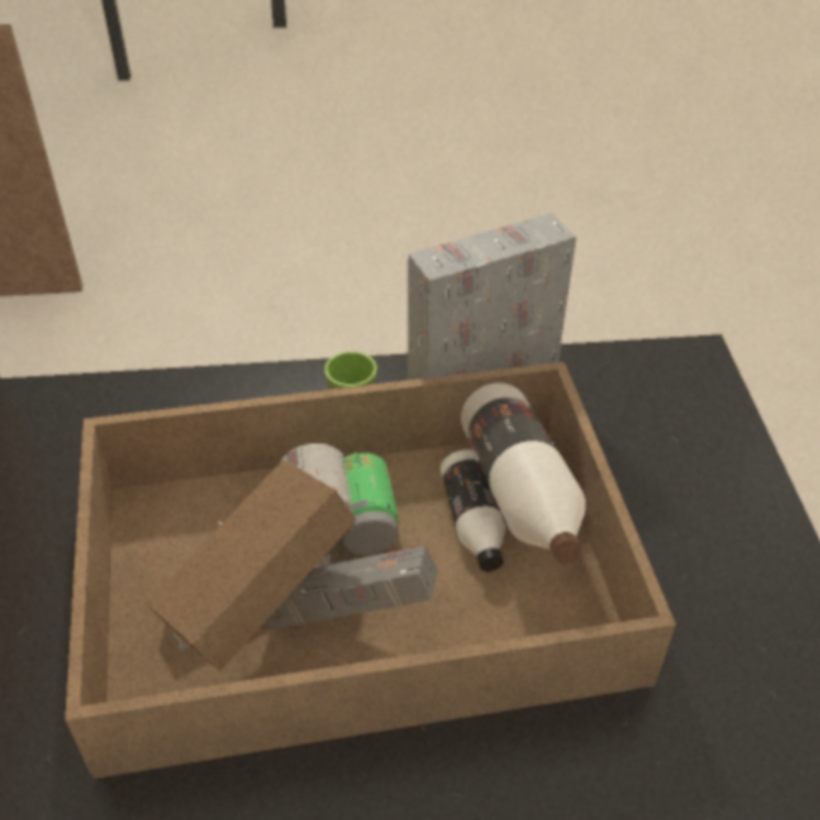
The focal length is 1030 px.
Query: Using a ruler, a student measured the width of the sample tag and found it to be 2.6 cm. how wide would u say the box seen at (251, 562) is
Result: Approx. 10.2 cm.
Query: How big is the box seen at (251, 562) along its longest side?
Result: Approx. 20.9 cm.
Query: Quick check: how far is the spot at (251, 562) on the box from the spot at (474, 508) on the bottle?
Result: Approx. 30.3 cm.
